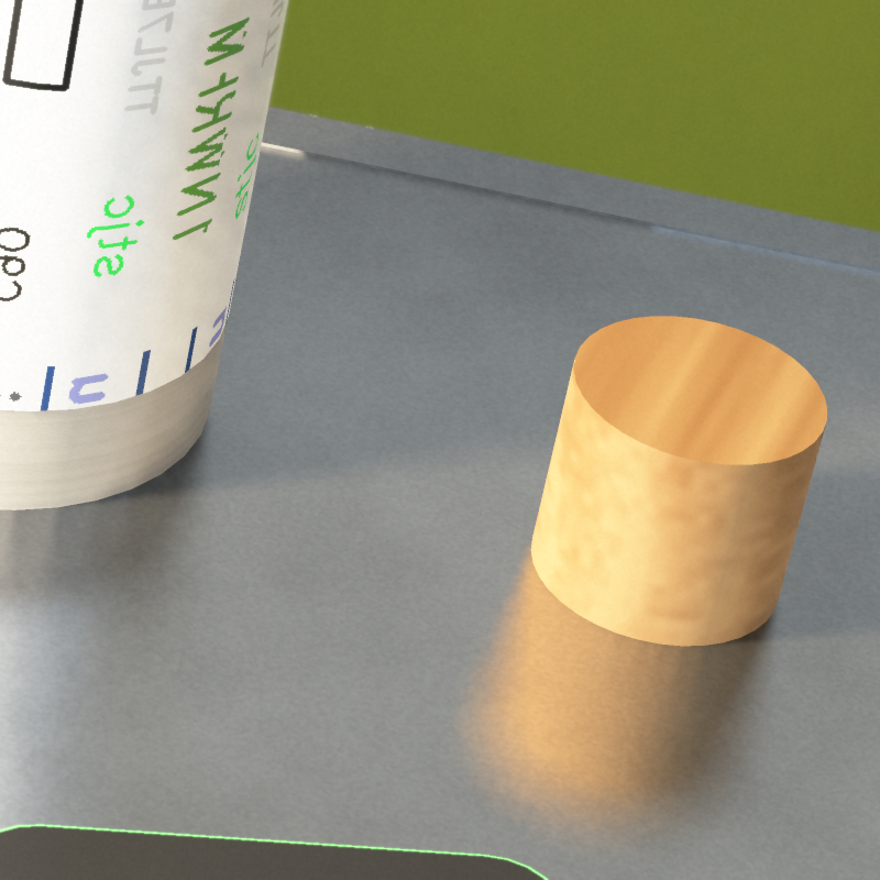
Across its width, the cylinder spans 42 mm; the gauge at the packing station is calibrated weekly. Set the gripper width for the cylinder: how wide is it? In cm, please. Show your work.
Real size = 4.2 cm, as given
So the width is 4.2 cm.
